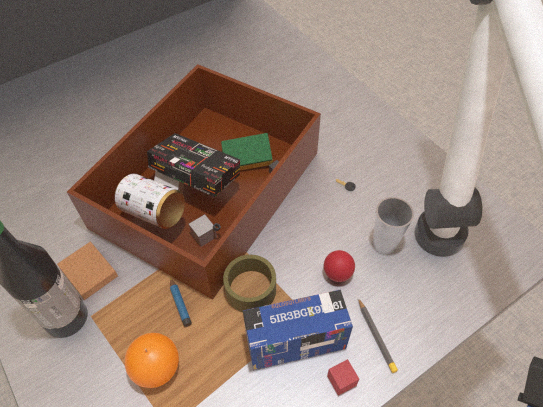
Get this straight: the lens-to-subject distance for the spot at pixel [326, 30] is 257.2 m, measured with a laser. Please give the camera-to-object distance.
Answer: That 257.2 m doesn't fit this picture. I'd estimate 257.2 cm.
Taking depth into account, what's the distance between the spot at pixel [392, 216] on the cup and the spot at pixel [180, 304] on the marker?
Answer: 41.5 cm
